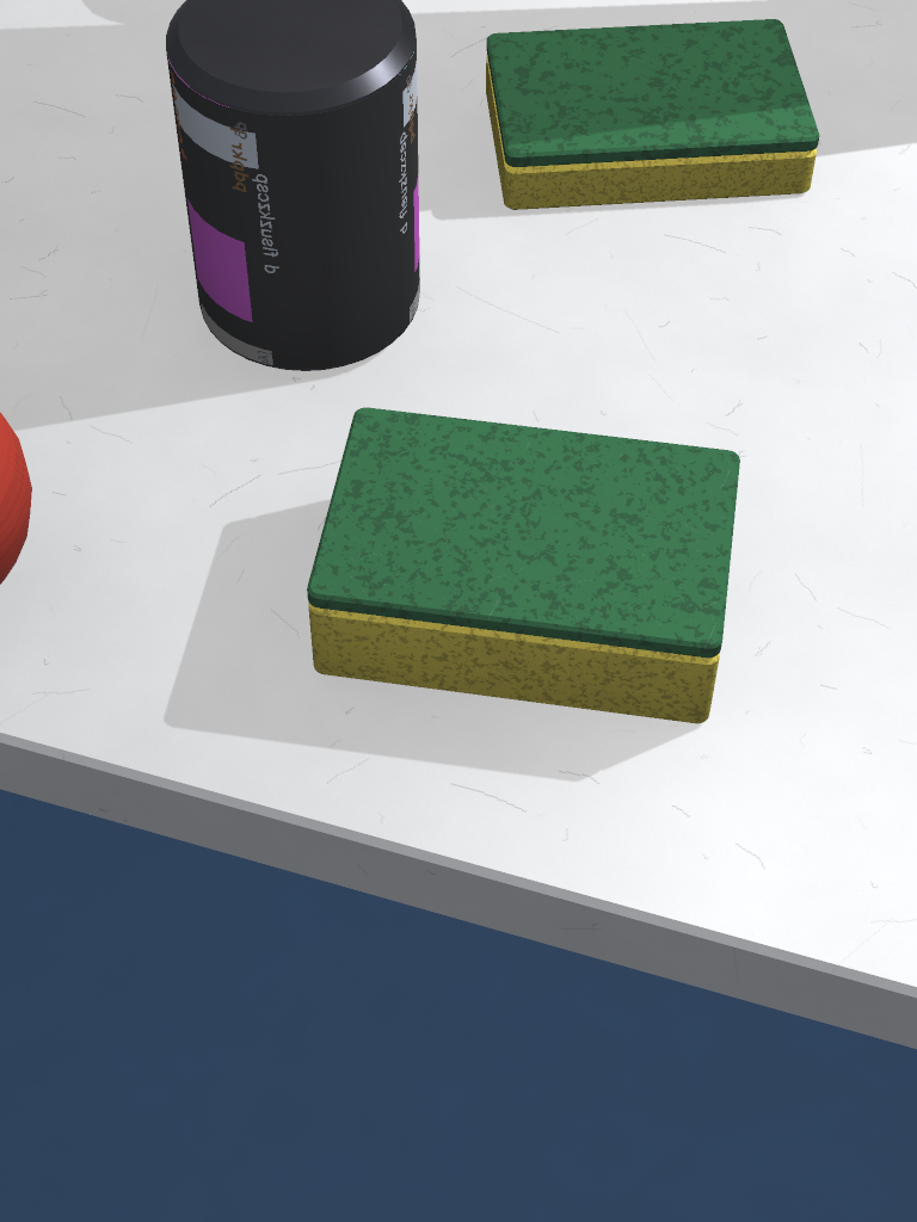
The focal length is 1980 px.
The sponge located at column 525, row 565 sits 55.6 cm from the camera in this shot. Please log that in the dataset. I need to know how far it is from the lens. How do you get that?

Distance from the camera = 55.6 cm (as stated)
There's nothing to calculate: the depth is 55.6 cm.
